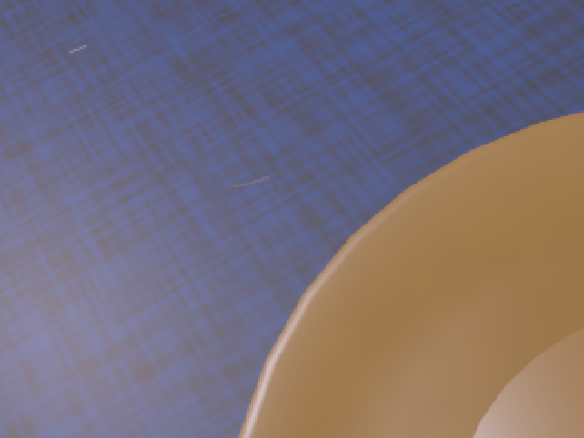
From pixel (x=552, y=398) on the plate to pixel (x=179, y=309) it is 9.9 centimeters.
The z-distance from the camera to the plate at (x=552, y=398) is 20.8 centimeters.
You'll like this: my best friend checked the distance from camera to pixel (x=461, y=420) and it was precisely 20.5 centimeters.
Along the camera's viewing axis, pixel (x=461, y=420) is 20.5 centimeters out.
